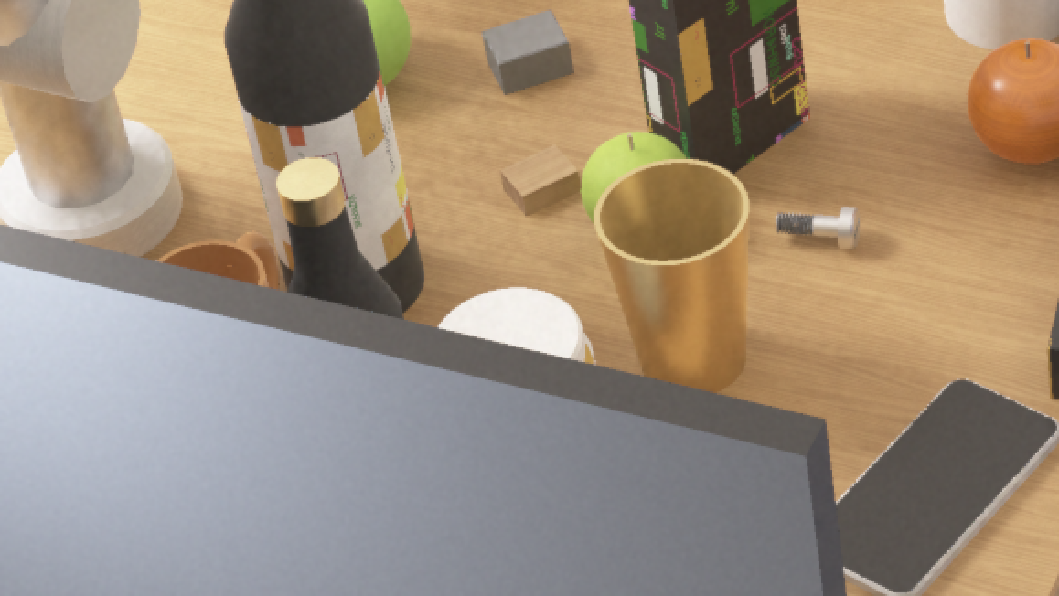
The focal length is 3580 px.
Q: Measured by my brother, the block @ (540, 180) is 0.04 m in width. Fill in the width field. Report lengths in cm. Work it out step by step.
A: Physical size = 4.0 cm (your figure)
No estimate is needed, so the answer is 4.0 cm.
